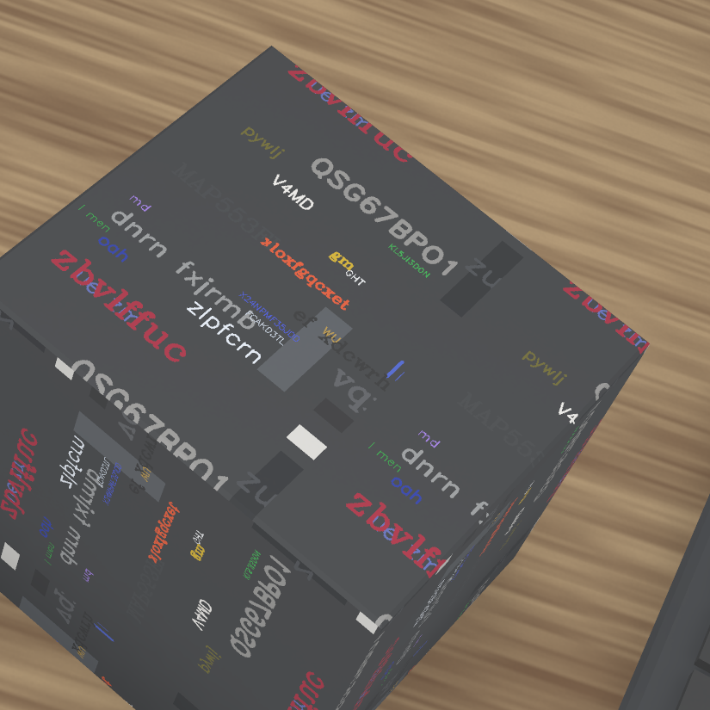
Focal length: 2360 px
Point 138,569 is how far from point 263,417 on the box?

0.045 metres

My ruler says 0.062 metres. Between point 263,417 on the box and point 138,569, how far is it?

0.062 metres

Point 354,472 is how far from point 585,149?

0.282 metres

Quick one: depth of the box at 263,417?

0.589 metres

